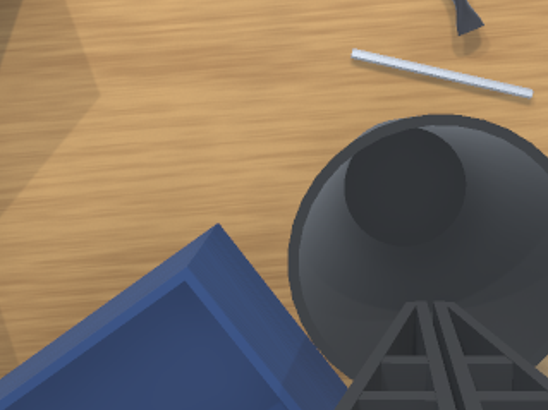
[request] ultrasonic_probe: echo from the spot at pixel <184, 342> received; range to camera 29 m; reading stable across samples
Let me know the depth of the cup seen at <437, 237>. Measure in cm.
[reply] 26.4 centimeters.
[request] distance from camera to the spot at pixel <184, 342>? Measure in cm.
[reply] About 28.9 centimeters, going by the photo. Is 29 m a typo?
